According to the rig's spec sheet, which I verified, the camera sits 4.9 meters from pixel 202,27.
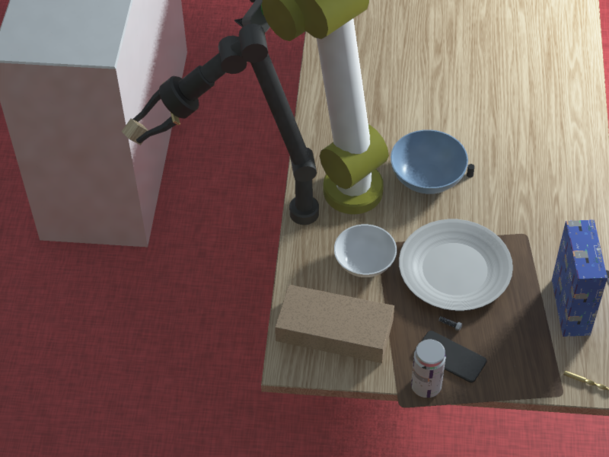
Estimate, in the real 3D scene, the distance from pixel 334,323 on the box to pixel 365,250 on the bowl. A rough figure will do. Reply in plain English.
Straight line: 0.3 meters.
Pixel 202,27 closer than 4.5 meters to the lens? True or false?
False.
